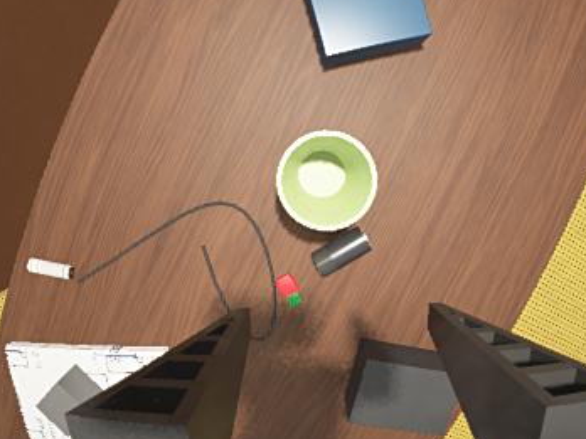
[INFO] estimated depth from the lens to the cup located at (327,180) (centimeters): 44
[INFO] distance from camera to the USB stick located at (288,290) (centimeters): 45
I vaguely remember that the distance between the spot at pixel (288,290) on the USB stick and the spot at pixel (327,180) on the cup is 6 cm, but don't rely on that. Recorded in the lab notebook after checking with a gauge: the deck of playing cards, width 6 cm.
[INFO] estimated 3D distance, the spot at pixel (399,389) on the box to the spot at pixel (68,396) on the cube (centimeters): 32
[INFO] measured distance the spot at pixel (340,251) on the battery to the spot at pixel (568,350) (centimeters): 107
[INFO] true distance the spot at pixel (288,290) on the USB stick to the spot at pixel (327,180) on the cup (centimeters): 11
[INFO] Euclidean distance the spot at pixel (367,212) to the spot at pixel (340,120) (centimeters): 9
